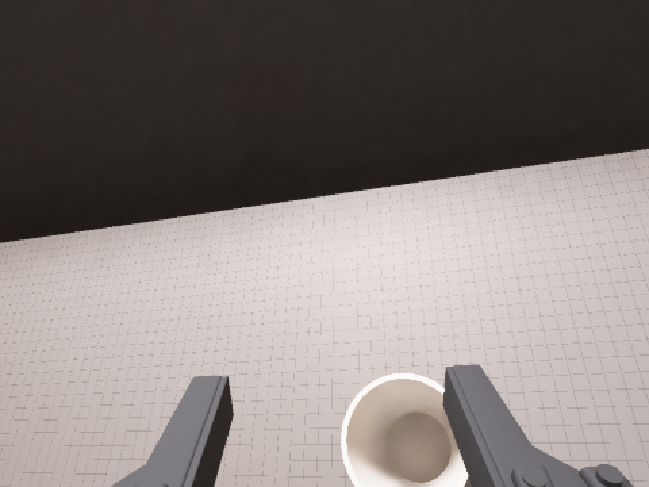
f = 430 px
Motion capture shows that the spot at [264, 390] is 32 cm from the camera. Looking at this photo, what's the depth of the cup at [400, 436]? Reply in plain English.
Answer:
The camera is 28 cm from the cup at [400, 436].
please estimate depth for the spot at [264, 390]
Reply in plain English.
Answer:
That's given as 32 cm.
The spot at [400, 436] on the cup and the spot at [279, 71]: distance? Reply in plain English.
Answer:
38 cm
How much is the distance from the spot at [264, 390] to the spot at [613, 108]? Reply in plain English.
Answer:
I get 50 cm.
